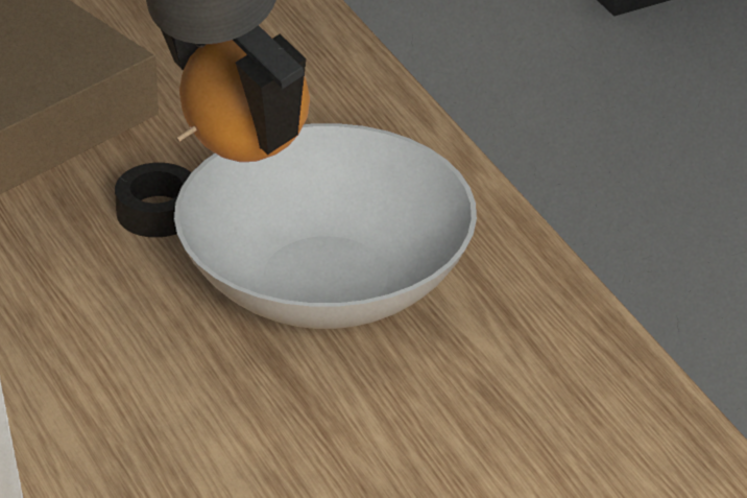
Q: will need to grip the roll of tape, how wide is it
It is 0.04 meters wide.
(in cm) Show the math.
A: Actual size = 4.0 cm (as stated)
No estimate is needed, so the answer is 4.0 cm.
